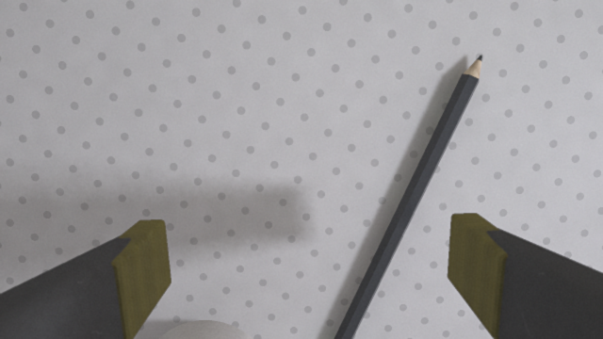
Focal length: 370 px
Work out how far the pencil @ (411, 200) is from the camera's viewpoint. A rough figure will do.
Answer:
6 inches.
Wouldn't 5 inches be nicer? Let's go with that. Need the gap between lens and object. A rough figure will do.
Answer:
6 inches.
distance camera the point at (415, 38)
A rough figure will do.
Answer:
5 inches.
